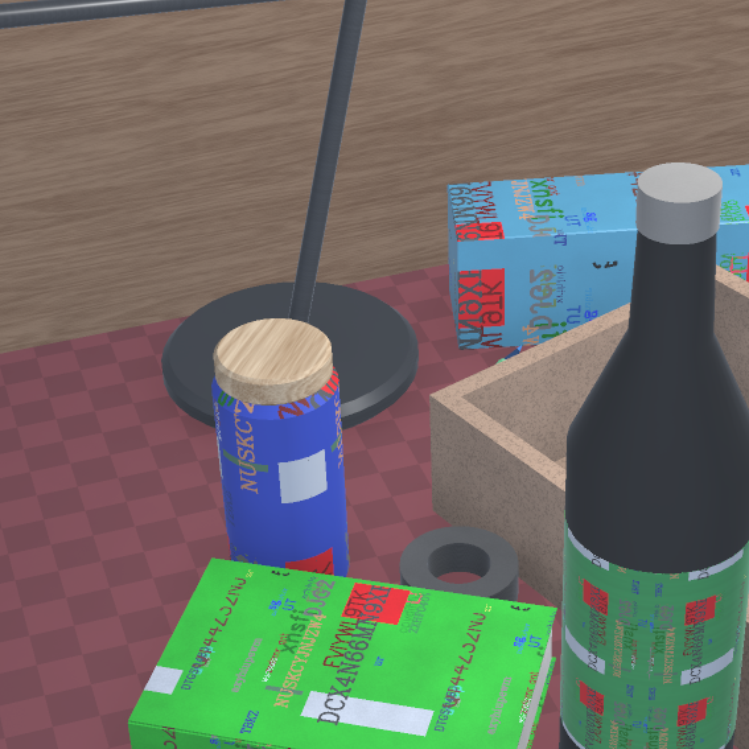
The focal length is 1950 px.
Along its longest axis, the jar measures 12.3 centimetres.
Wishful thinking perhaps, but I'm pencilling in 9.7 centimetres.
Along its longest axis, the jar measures 12.3 centimetres.
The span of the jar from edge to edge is 5.9 centimetres.
